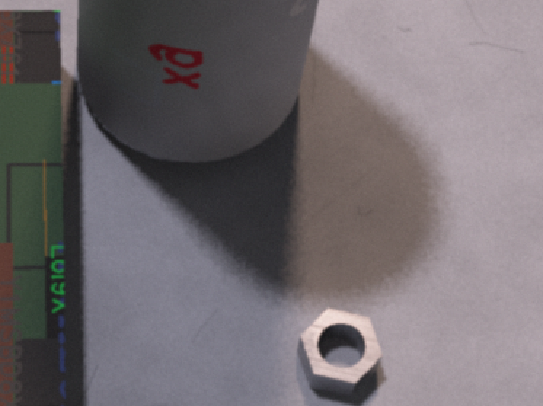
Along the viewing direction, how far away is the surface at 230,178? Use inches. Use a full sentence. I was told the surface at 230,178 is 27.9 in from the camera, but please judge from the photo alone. The distance from the camera to the surface at 230,178 is 18.6 in.
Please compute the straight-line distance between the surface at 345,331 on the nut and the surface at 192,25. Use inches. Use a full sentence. The direct distance between the surface at 345,331 on the nut and the surface at 192,25 works out to 3.2 in.
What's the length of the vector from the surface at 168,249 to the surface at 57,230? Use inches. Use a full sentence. The segment joining the surface at 168,249 and the surface at 57,230 has a length of 1.4 in.
